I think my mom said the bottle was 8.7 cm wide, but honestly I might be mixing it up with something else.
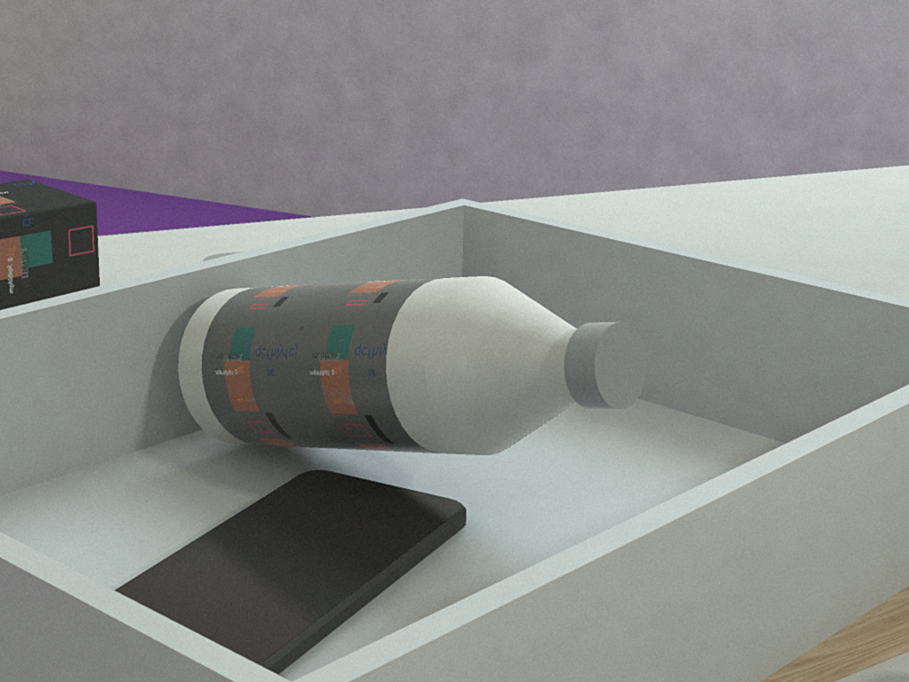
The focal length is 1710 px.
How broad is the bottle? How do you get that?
Distance from the camera ≈ 63.9 cm
Endpoints: (412, 280), (412, 452)
Span in the image = 452 - 280 = 172 px
True span = distance from the camera * span in the image / focal length = 63.9 * 172 / 1710 = 6.4 cm
